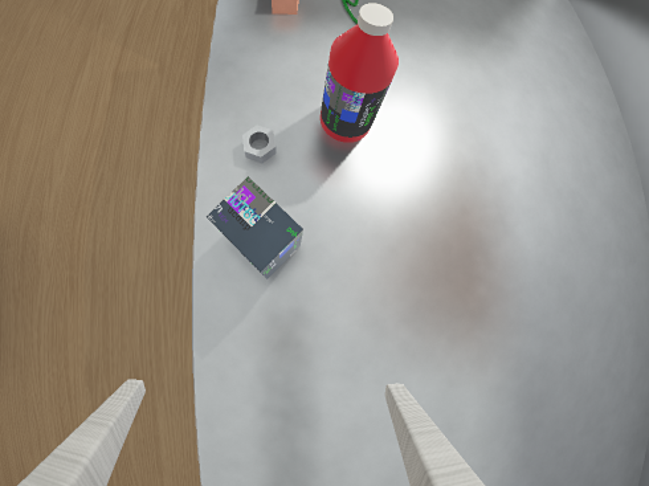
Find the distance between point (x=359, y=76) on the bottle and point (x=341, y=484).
~0.457 m.
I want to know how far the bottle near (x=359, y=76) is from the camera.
~0.305 m.
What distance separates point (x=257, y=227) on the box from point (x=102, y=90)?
~1.614 m.
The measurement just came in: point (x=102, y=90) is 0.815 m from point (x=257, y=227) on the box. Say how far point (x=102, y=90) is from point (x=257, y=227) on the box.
0.815 m.
